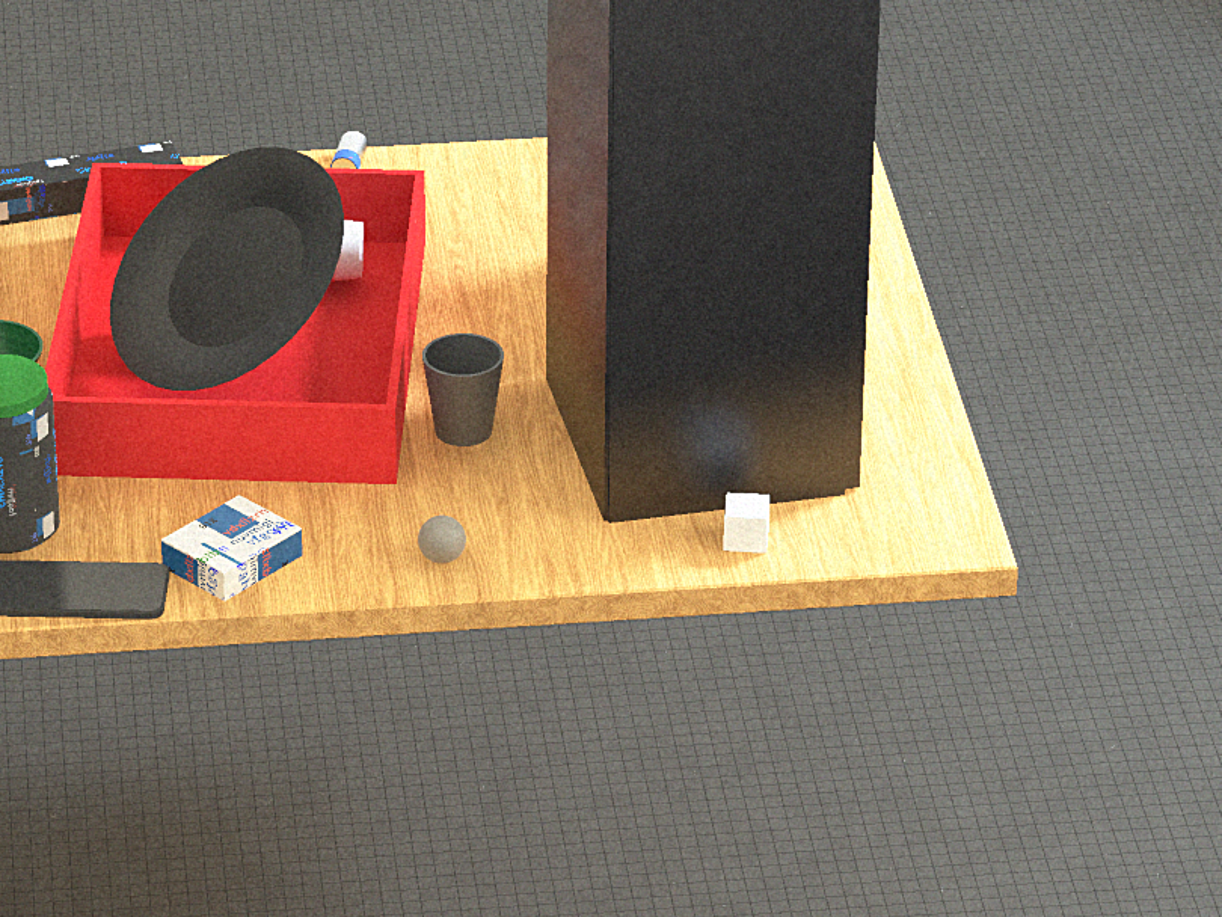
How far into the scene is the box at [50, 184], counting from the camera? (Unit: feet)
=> around 16 ft
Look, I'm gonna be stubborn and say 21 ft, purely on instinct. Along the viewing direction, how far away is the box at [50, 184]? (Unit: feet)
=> around 16 ft
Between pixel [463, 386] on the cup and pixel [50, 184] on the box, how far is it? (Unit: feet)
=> around 2 ft
